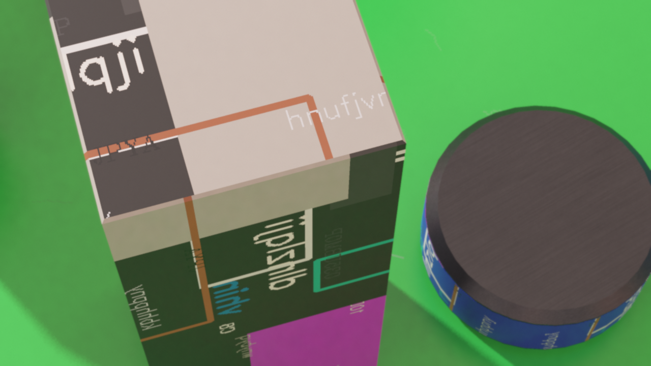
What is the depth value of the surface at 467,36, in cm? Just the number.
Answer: 58.9
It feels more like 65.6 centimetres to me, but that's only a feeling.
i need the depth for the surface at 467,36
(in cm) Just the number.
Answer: 58.9
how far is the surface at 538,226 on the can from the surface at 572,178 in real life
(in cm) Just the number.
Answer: 2.3
